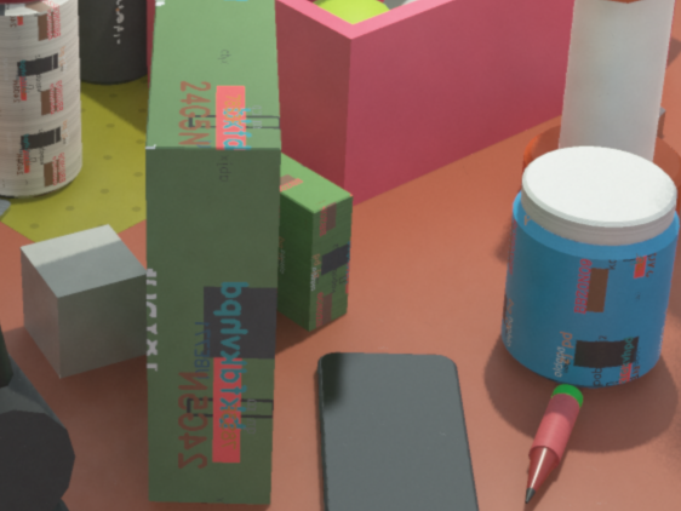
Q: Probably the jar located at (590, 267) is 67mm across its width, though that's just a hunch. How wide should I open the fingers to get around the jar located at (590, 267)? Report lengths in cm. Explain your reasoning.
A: Depth ≈ 103.5 cm
Edges: (507, 259), (671, 275)
Span in the image = √((671 − 507)² + (275 − 259)²) = 165 px
Focal length ≈ 1960 px
True span = depth × span in the image ÷ focal length = 103.5 × 165 ÷ 1960 = 8.7 cm
